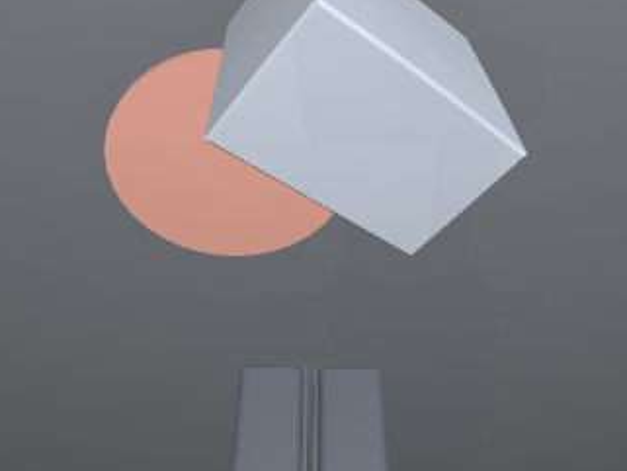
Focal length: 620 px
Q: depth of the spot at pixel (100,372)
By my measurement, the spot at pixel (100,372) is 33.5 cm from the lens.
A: 33.5 cm
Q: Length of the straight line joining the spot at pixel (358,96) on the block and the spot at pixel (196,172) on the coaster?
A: About 11.2 cm
